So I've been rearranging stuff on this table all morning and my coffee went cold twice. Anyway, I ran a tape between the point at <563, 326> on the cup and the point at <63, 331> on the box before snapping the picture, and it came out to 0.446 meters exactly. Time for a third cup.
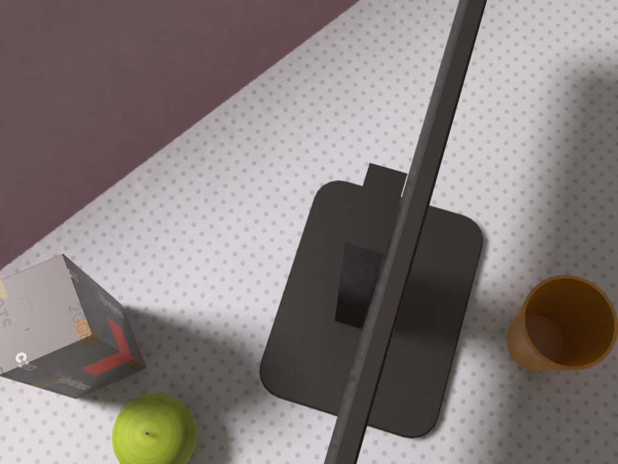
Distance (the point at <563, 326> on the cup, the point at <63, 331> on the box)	0.446 meters
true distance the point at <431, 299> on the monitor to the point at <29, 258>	0.39 meters
